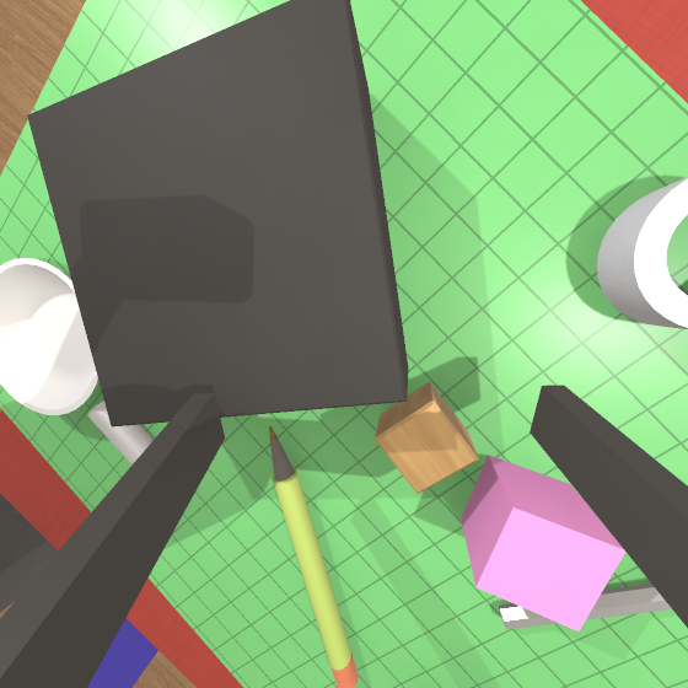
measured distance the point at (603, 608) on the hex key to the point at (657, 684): 4.9 cm
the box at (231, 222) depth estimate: 9.1 cm
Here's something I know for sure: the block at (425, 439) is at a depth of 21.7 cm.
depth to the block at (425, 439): 21.7 cm
